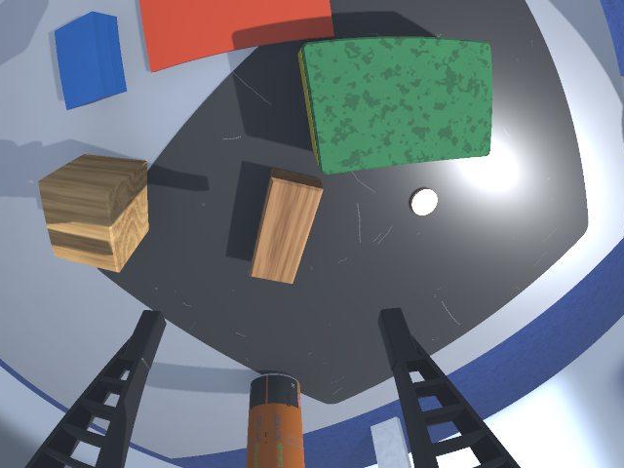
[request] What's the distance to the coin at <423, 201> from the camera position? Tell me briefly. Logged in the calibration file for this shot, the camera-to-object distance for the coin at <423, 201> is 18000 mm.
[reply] I think there's been a mix-up: it looks like 183 mm, not 18000 mm.
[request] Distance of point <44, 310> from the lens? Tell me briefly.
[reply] The camera is 215 mm from point <44, 310>.
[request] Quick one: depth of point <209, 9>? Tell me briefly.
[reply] Point <209, 9> sits about 112 mm away.
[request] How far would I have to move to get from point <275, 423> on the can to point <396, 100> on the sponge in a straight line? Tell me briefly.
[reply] Roughly 260 mm.
